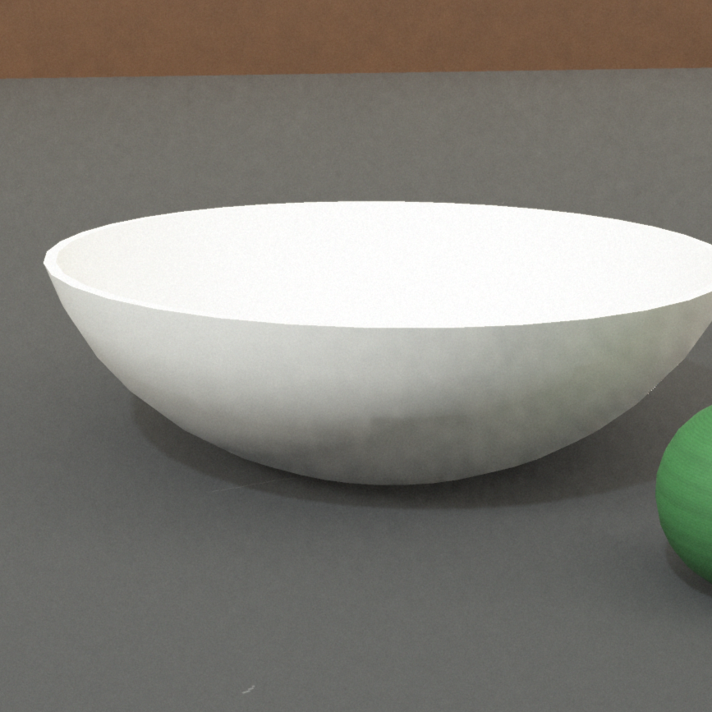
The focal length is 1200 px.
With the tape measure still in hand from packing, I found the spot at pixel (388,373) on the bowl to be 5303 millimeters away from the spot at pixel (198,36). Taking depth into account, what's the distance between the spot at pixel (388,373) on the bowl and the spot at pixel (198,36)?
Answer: 5303 millimeters
